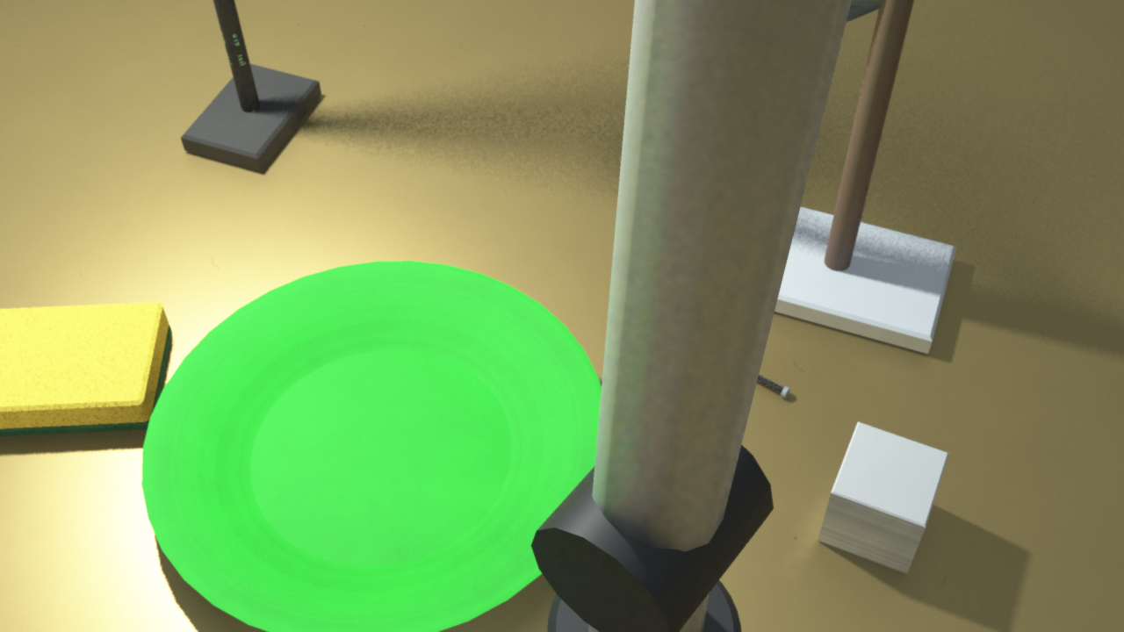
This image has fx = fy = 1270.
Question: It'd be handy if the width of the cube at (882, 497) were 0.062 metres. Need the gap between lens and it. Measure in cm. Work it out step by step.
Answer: Actual span ~ 4.5 cm
Edges: (836, 480), (929, 514)
Span in the image = sqrt((929 - 836)**2 + (514 - 480)**2) = 99 px
Depth = focal length * actual span / span in the image = 1270 * 4.5 / 99 = 57.7 cm
